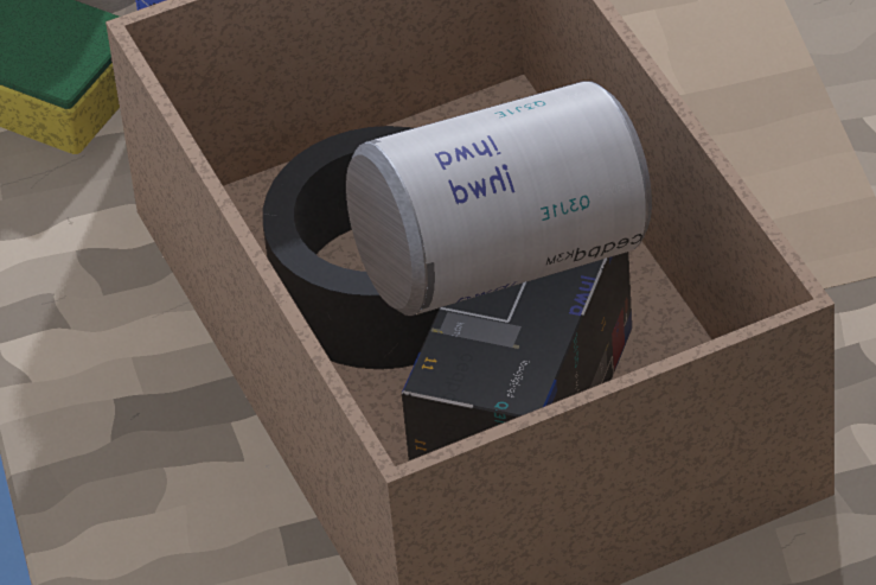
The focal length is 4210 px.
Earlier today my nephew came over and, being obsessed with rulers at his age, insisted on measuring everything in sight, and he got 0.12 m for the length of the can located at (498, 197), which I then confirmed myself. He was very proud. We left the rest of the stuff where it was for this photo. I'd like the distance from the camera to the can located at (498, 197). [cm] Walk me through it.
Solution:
True size = 12.0 cm (as stated)
Endpoints: (354, 238), (644, 155)
Apparent size = √((644 − 354)² + (238 − 155)²) = 302 px
Distance from the camera = focal length × true size ÷ apparent size = 4210 × 12.0 ÷ 302 = 167.3 cm
